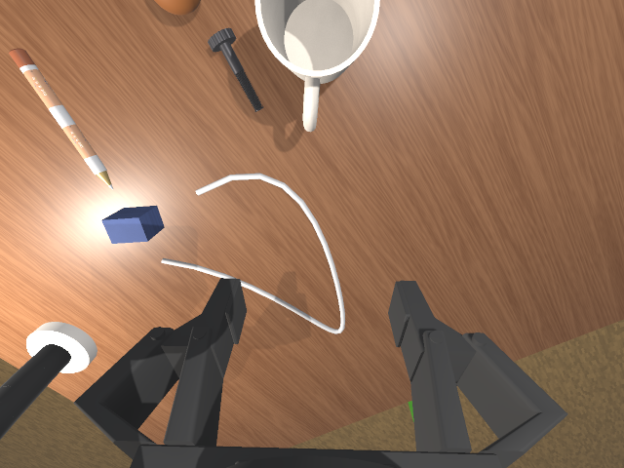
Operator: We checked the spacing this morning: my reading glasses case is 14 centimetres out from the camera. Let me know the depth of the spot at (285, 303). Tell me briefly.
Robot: It's about 38 centimetres away.
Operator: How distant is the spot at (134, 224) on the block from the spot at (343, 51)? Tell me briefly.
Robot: About 27 centimetres, straight-line.
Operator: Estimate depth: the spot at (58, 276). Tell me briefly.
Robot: 38 centimetres or so.
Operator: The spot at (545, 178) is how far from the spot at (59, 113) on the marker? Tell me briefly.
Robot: It's about 50 centimetres.
